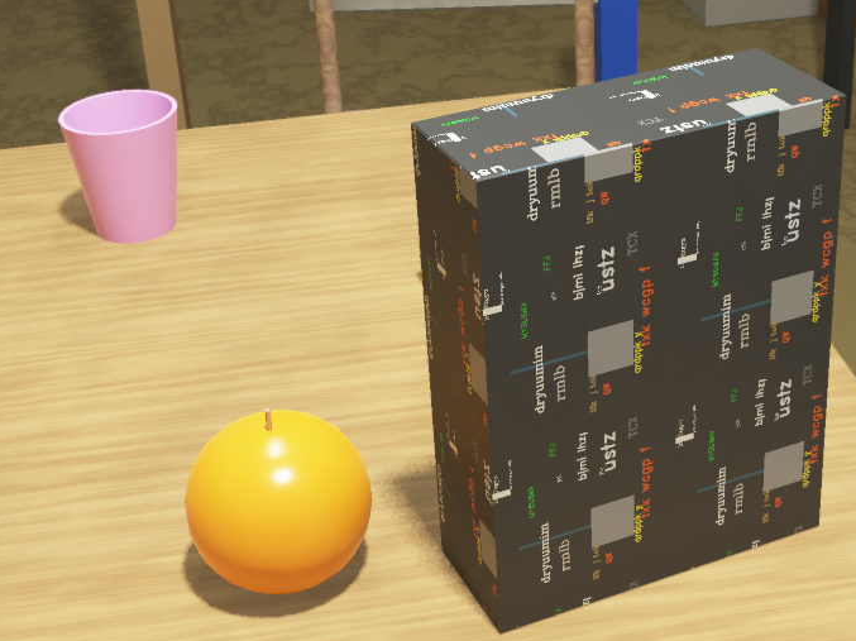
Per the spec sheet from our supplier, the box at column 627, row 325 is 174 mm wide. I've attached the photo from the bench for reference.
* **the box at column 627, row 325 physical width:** 174 mm.
